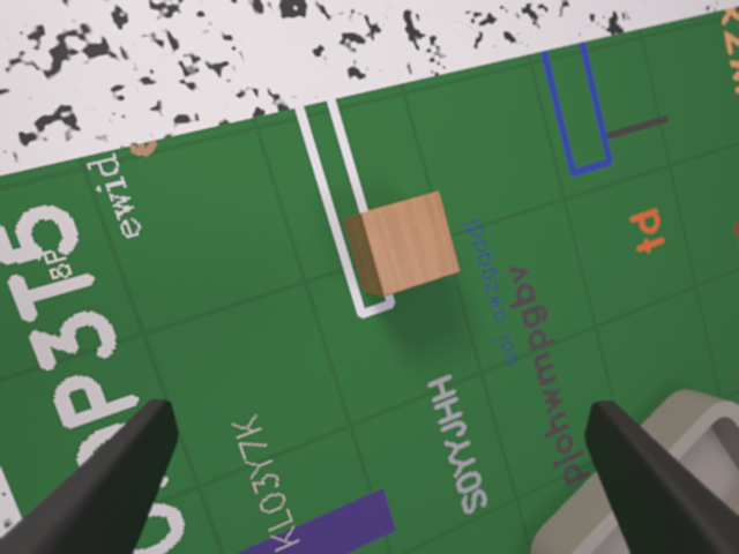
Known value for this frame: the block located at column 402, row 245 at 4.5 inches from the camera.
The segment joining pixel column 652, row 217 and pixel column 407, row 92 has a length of 3.6 inches.
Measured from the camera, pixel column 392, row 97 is 5.3 inches away.
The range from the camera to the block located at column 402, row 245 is 4.5 inches.
